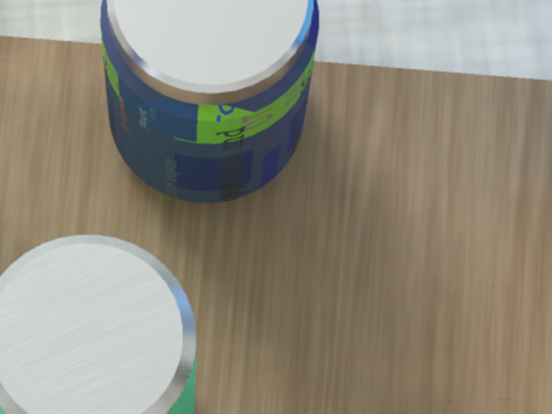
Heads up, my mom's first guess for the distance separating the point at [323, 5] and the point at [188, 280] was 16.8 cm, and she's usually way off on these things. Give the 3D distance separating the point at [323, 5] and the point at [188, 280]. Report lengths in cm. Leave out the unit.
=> 11.8
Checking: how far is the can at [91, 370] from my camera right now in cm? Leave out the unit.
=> 64.9
